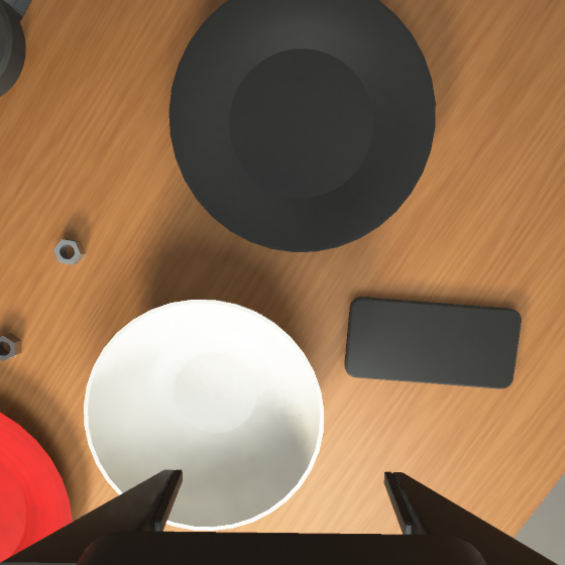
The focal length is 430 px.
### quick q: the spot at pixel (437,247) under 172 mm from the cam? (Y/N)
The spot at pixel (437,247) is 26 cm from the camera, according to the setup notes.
N

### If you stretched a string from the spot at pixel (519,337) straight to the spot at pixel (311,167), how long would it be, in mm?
approx. 160 mm

